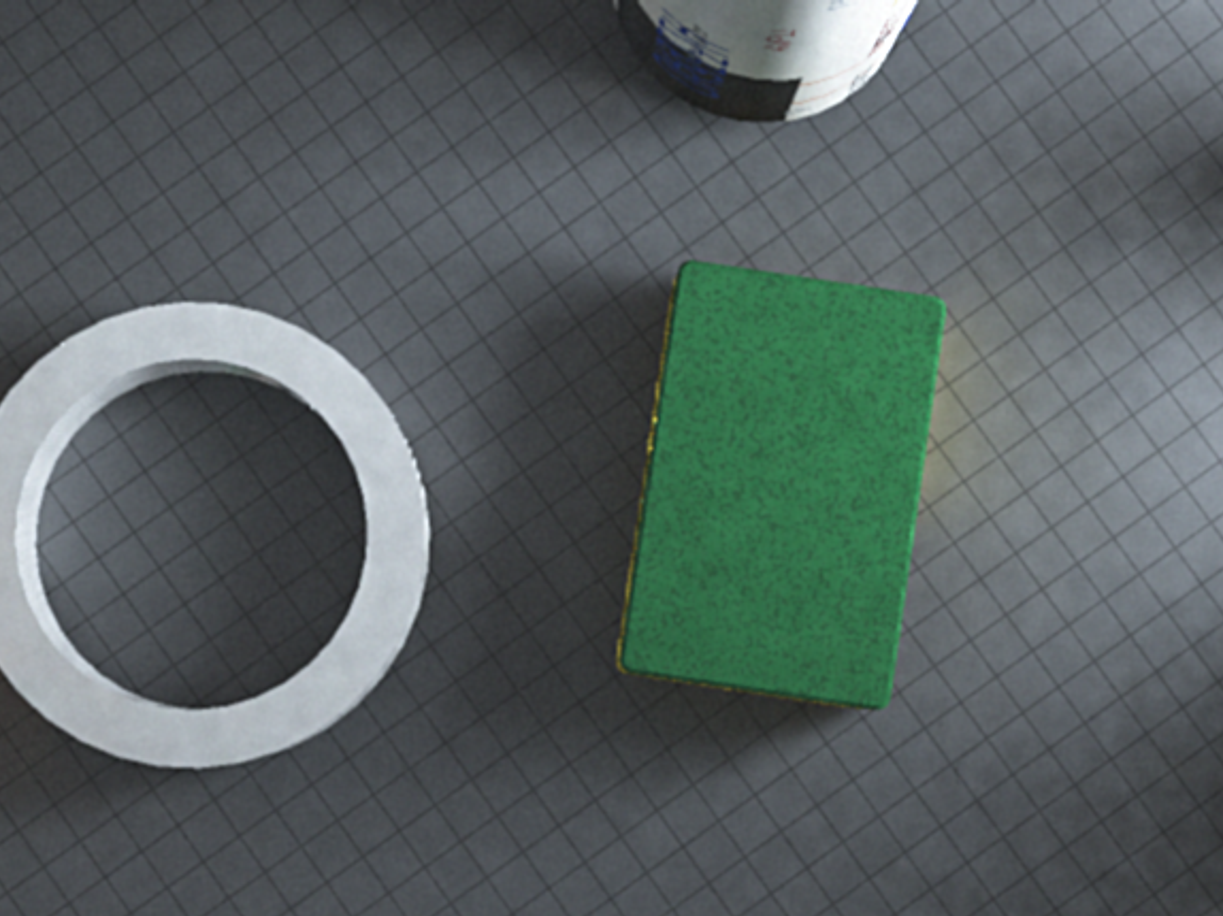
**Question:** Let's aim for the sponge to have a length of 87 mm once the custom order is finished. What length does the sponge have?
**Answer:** 89 mm.

